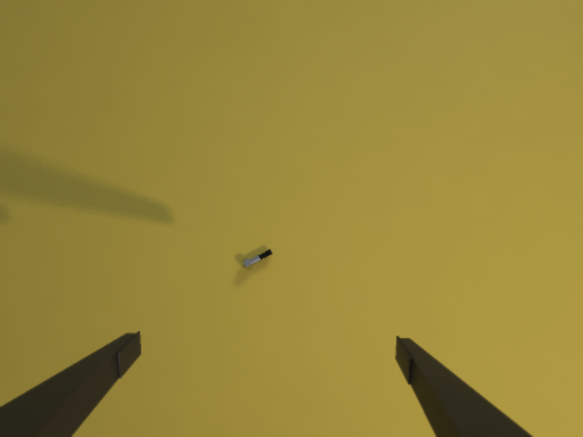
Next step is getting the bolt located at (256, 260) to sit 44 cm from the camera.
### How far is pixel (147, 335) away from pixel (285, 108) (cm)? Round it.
20 cm

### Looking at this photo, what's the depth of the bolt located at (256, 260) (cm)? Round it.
24 cm

